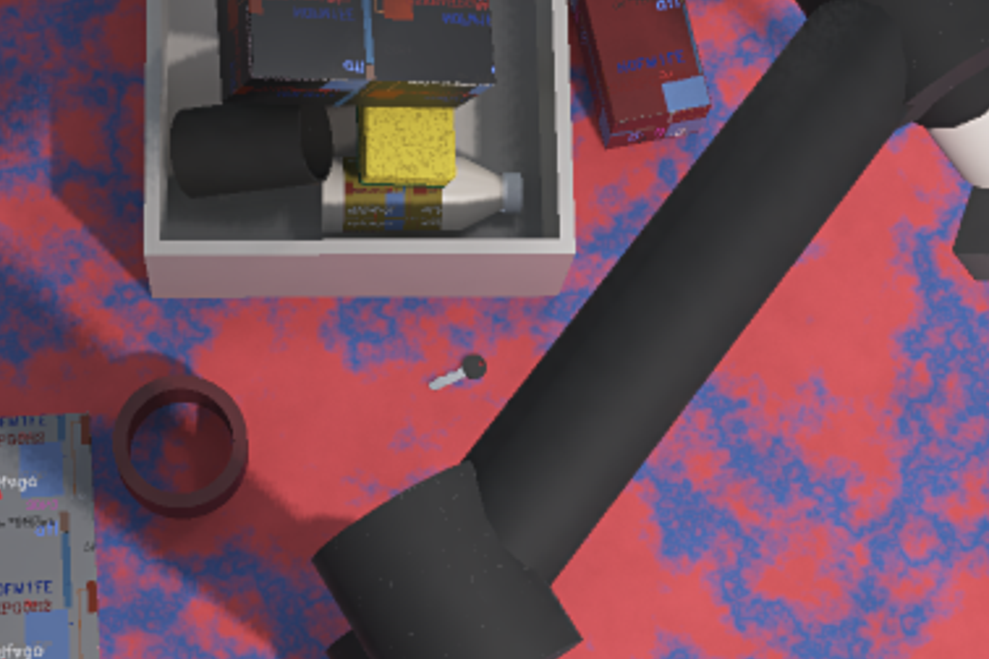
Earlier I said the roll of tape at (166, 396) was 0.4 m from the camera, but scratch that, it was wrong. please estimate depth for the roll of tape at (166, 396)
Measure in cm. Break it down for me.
True size ≈ 9.5 cm
Opposite edges: (113, 447), (247, 447)
Size in pixels = 247 - 113 = 134 px
Focal length ≈ 2650 px
Distance = focal length × true size / size in pixels = 2650 × 9.5 / 134 = 187.9 cm
